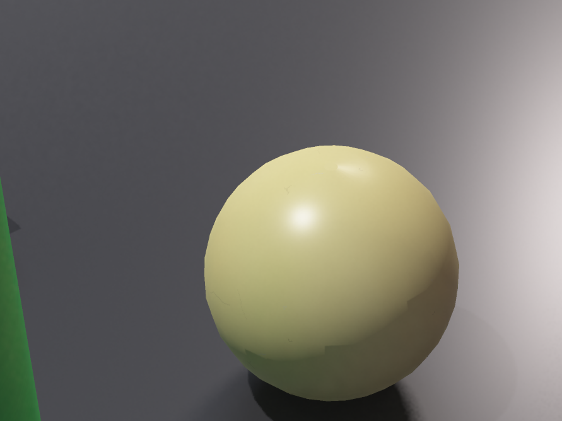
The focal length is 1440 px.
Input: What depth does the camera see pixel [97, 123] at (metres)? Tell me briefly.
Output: That's 0.351 meters.
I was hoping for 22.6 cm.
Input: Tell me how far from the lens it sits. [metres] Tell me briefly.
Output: It's 0.351 meters away.
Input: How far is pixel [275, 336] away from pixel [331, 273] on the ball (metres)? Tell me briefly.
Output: I get 0.015 meters.
